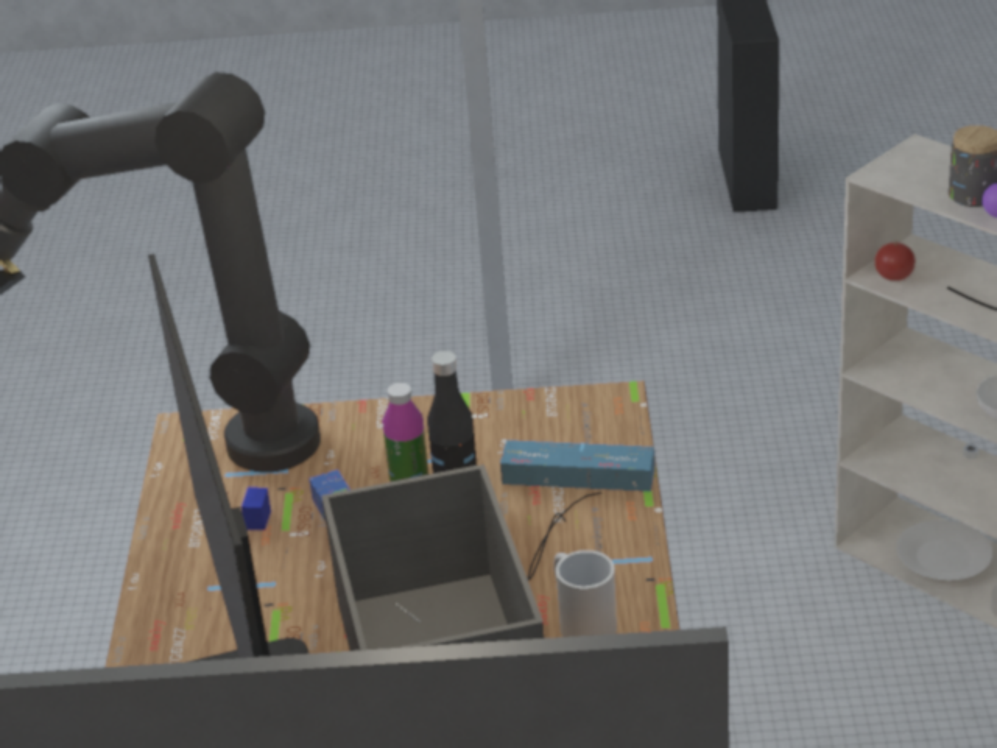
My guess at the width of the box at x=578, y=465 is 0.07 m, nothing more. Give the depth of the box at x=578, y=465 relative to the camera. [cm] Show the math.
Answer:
Real size ≈ 6.0 cm
Opposite edges: (576, 486), (578, 443)
Size in pixels = √((578 − 576)² + (486 − 443)²) = 43 px
Focal length ≈ 2010 px
Depth = focal length × real size / size in pixels = 2010 × 6.0 / 43 = 280.5 cm
